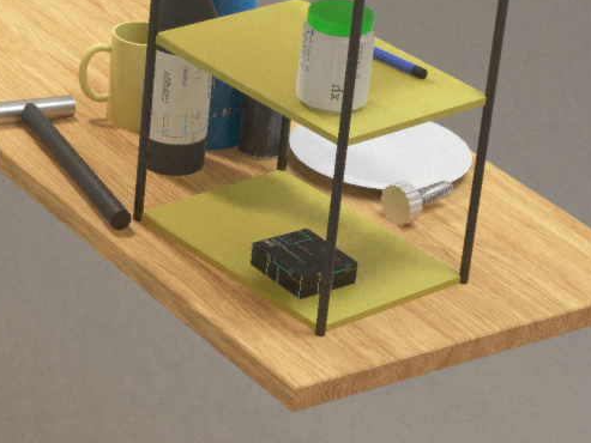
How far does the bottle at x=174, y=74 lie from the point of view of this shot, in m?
2.93 m.
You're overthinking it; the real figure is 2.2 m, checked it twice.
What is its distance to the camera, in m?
2.2 m.
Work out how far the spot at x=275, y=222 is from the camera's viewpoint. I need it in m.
2.17 m.
